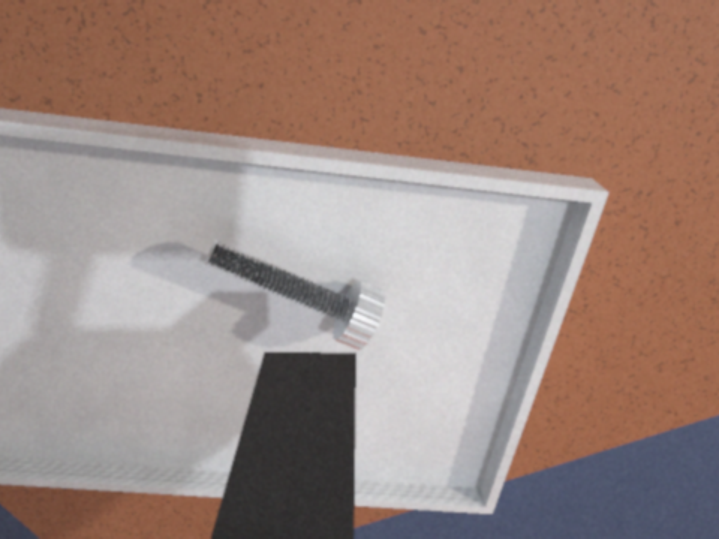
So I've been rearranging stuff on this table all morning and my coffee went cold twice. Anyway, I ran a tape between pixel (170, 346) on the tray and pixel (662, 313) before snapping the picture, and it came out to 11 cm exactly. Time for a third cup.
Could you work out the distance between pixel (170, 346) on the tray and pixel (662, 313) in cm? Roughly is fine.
11 cm
